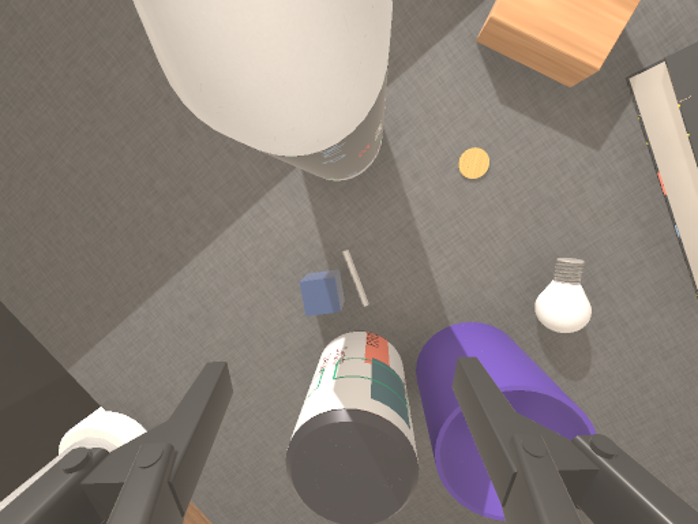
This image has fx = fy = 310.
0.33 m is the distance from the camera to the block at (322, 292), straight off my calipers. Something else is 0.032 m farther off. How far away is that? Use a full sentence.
Going by the figure you gave, it's 0.362 m.
